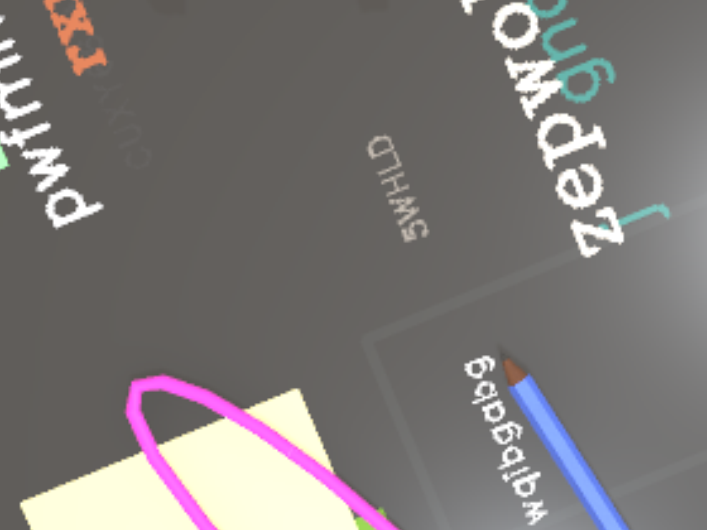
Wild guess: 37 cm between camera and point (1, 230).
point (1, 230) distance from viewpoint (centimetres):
30
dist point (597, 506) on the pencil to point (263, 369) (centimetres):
11
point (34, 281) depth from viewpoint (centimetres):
30
